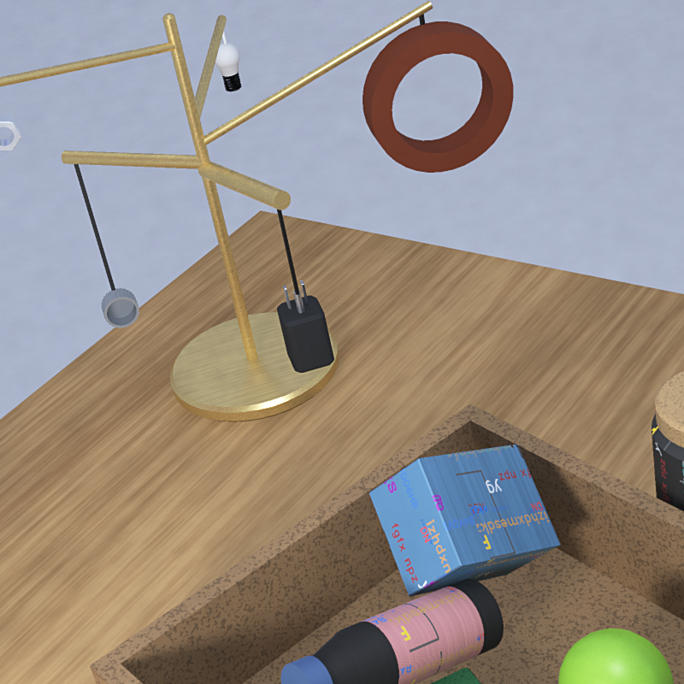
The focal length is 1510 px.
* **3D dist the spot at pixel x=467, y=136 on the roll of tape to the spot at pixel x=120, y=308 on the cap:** 12.1 inches.
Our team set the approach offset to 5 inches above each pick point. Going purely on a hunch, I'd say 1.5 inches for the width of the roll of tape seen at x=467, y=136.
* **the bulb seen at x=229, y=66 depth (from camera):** 48.1 inches.
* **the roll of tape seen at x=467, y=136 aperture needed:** 4.2 inches.
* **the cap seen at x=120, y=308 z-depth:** 47.4 inches.
